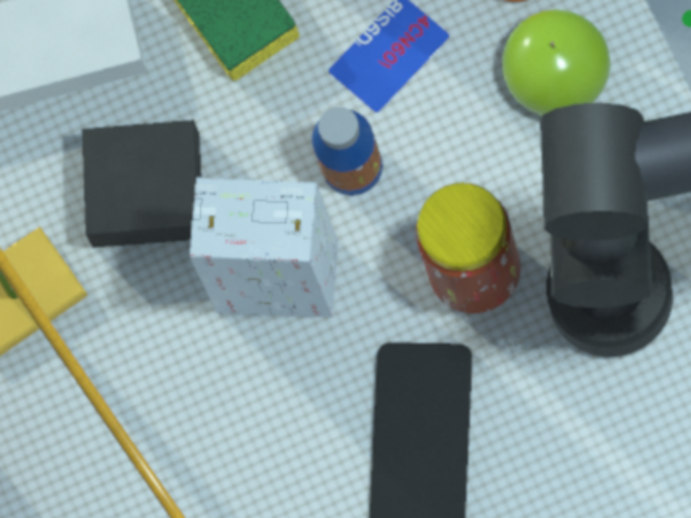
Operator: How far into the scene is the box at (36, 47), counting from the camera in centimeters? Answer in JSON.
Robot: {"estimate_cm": 376}
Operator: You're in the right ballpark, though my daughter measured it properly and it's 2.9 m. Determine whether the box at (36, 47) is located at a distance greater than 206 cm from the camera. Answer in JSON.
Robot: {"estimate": true}
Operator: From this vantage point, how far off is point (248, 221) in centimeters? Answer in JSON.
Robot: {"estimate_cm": 276}
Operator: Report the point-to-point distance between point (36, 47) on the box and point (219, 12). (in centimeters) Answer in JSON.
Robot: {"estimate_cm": 11}
